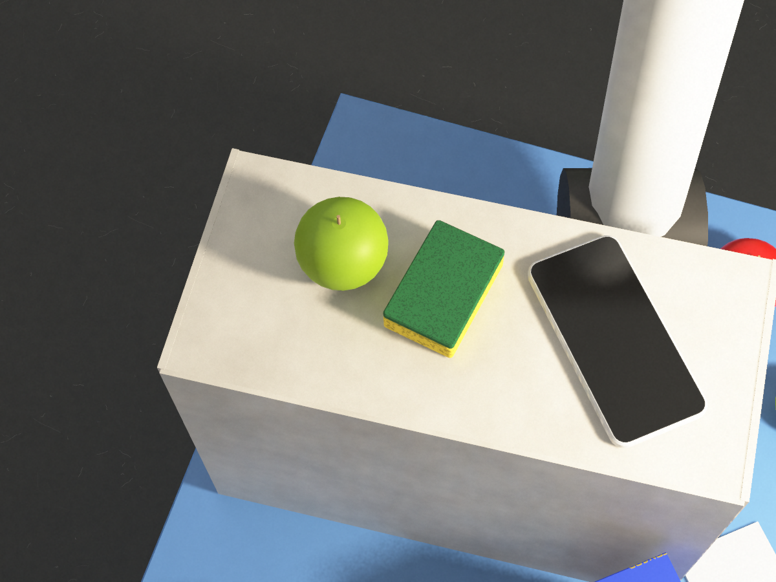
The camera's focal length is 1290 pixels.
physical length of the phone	16cm
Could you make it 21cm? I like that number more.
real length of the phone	16cm
